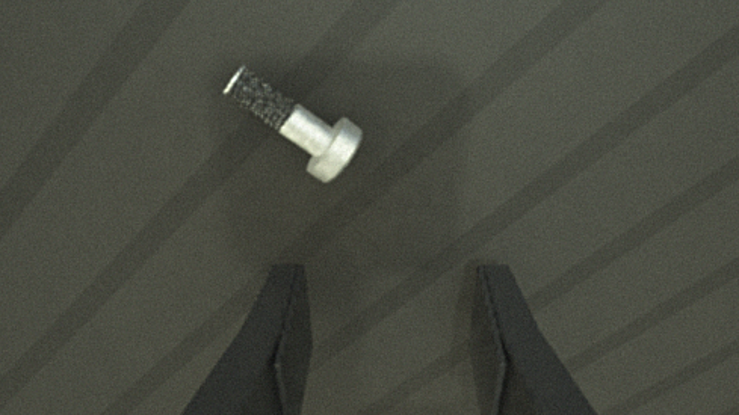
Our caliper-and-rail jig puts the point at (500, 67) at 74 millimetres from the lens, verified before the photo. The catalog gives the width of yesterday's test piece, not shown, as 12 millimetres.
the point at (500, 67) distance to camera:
74 millimetres
